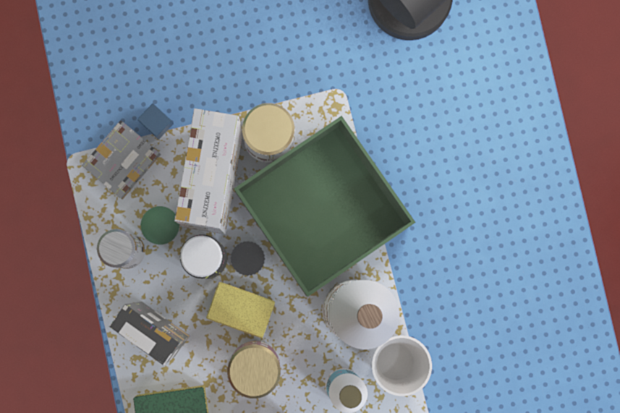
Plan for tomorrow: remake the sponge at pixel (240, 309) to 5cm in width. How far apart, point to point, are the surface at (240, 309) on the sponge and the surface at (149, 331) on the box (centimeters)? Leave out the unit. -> 20
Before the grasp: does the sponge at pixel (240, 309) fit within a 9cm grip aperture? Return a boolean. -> True
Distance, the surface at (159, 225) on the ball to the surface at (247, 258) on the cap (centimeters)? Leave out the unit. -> 14
